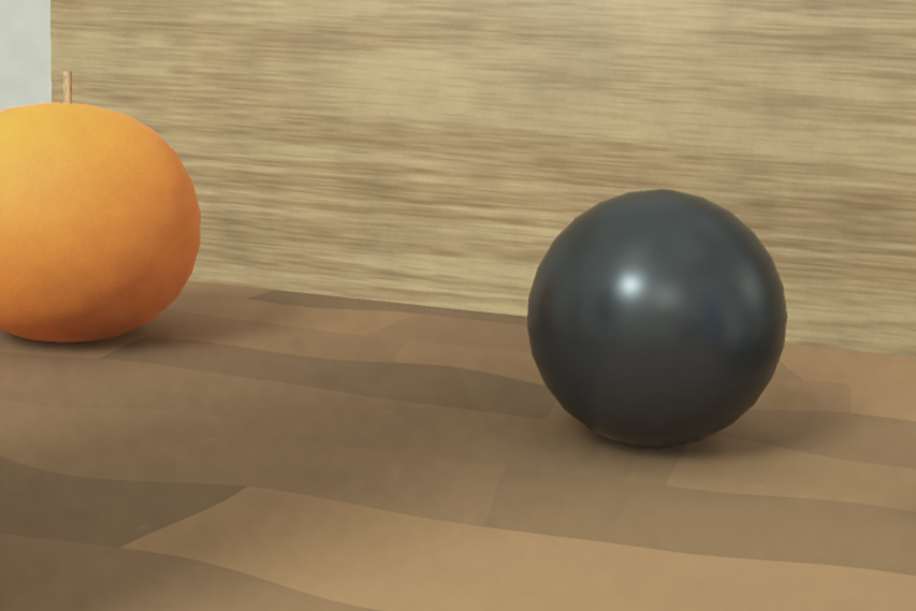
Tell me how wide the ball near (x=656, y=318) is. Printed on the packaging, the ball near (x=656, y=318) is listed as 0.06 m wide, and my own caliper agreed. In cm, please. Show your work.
Real size: about 6.0 cm (as stated)
No estimate is needed, so the answer is 6.0 cm.
